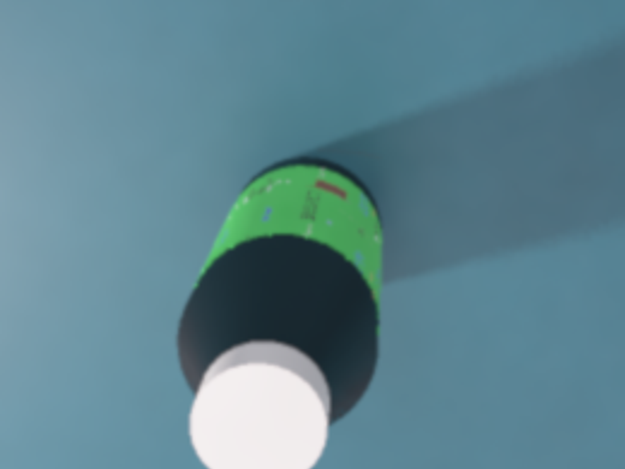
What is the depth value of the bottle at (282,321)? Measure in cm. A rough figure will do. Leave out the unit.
28
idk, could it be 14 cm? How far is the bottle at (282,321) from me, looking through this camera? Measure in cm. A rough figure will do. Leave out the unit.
28
